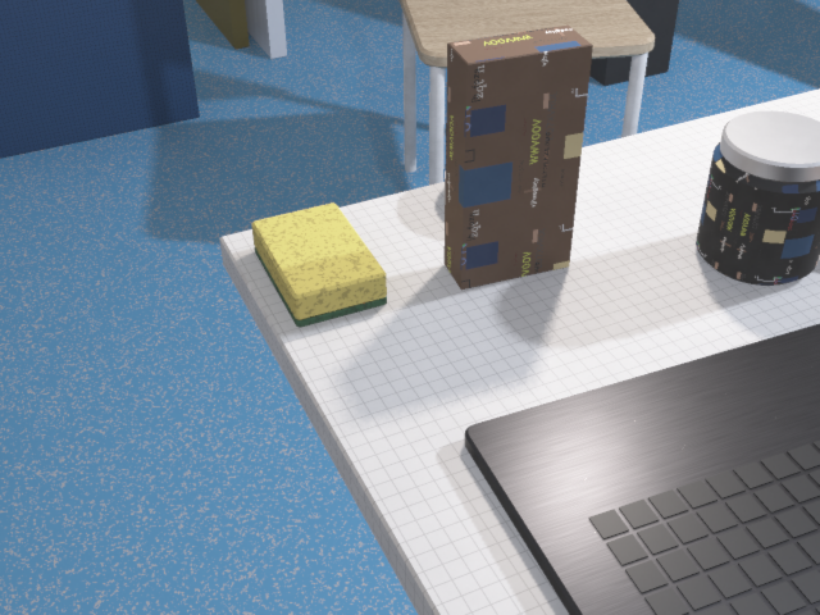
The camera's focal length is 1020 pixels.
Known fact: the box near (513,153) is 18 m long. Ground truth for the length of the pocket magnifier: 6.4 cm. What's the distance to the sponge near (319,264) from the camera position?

About 73.1 cm.

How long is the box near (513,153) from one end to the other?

I think there's been a mix-up: it looks like 18 cm, not 18 m.

